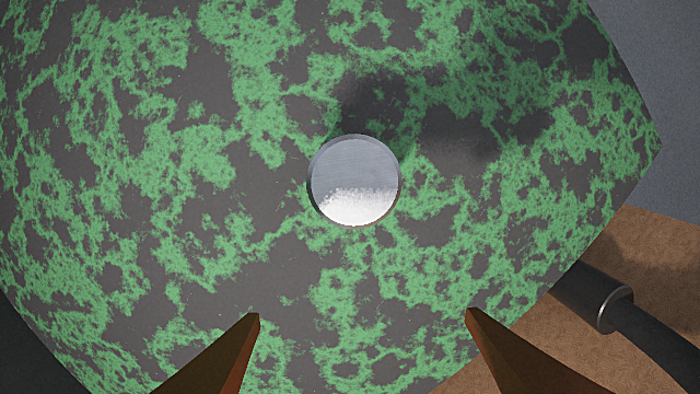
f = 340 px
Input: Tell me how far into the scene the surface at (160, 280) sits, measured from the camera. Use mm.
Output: Its depth is about 374 mm.
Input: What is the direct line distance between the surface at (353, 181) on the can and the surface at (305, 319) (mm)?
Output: Looks like 217 mm.
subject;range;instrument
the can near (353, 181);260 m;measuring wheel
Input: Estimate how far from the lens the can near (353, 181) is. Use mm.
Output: That 260 m doesn't fit this picture. I'd estimate 256 mm.
